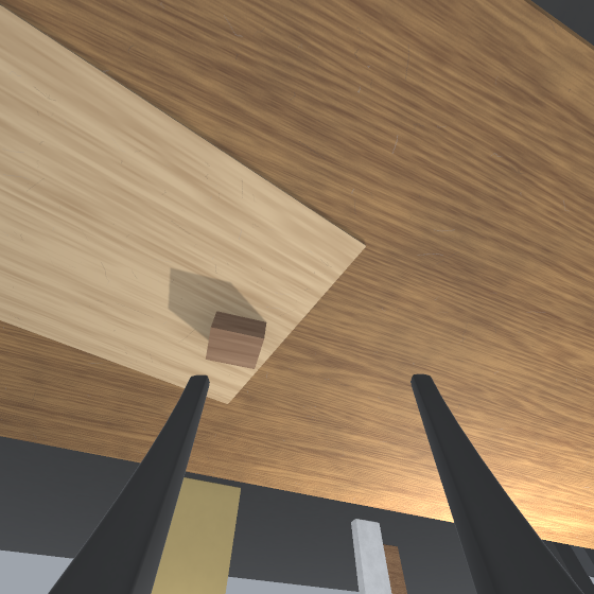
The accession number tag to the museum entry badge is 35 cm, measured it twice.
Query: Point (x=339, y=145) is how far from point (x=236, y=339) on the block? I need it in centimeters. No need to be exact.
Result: 16 cm.
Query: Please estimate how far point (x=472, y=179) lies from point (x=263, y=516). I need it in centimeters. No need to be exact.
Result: 290 cm.
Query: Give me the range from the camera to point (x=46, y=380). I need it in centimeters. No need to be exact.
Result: 31 cm.
